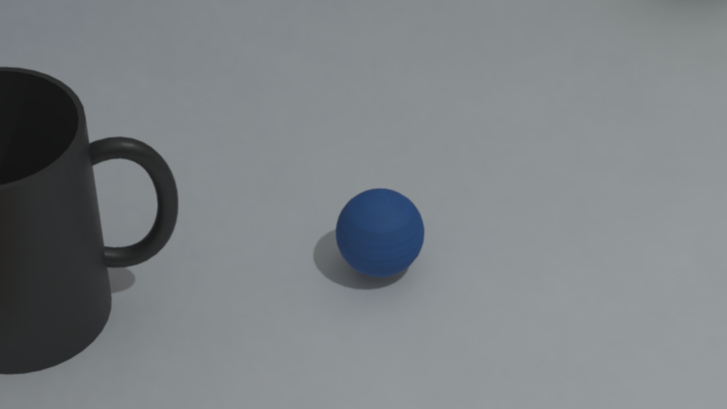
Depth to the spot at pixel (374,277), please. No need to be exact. 89cm.
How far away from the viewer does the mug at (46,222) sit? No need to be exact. 80cm.
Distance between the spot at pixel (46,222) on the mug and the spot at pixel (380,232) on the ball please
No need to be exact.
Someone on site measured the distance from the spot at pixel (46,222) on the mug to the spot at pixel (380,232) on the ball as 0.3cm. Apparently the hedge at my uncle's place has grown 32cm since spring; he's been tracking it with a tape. About 16cm, going by the photo. Is 0.3cm a typo?
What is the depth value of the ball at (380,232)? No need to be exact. 87cm.
